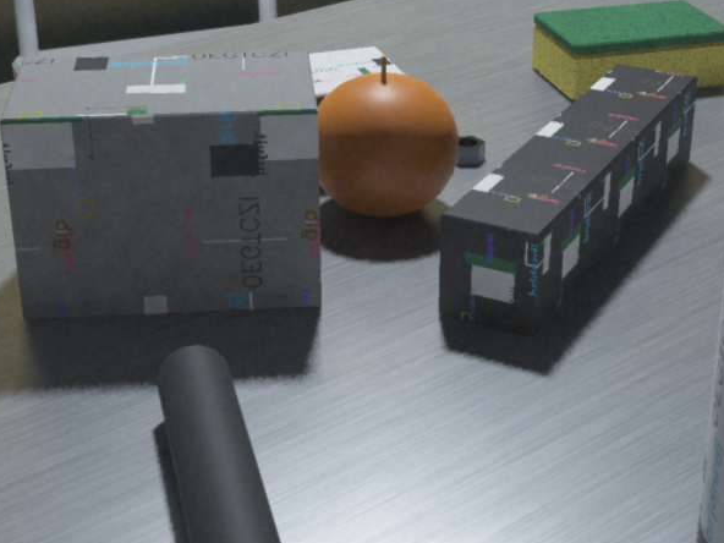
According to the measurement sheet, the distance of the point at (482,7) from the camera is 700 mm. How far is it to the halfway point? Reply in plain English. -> That comes to 350 mm.
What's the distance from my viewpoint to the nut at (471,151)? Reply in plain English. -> The depth is 526 mm.
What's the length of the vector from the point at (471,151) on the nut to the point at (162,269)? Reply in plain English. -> I get 147 mm.
